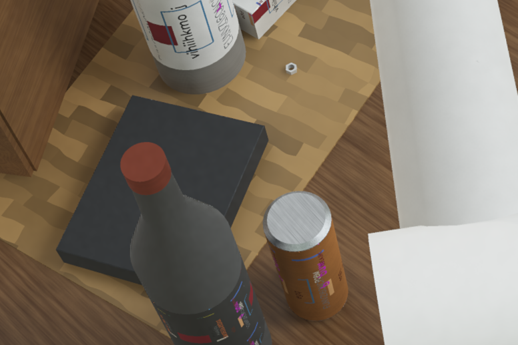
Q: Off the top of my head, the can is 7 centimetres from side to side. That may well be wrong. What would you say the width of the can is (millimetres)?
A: approximately 52 millimetres
